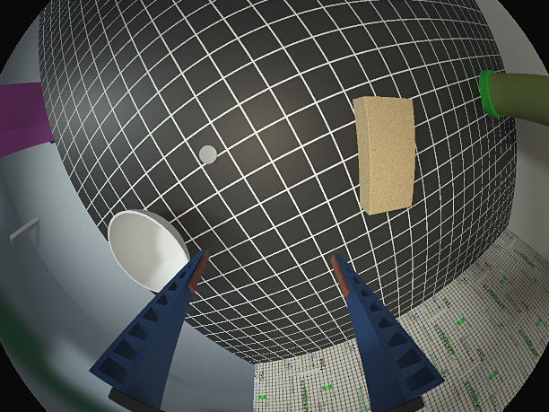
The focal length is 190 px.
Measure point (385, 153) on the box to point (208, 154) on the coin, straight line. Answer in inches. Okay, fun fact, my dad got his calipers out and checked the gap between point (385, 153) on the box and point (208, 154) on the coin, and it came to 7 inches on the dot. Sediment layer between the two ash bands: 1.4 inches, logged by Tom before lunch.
7 inches
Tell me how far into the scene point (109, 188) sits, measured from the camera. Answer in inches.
8 inches
